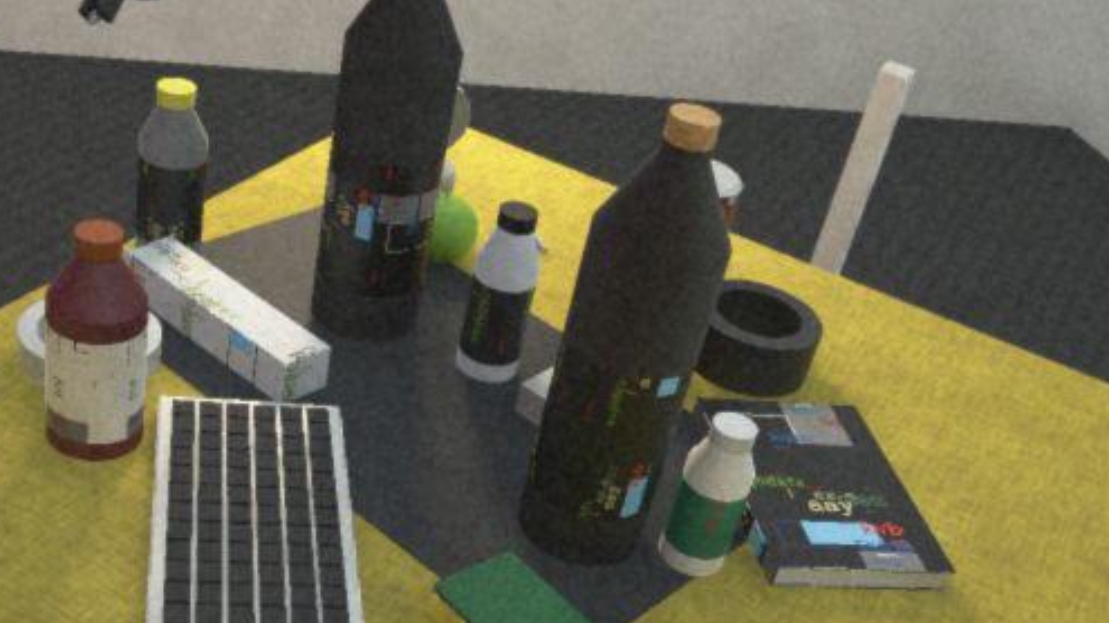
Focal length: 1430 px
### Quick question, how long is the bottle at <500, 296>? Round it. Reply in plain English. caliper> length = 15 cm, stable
15 cm.

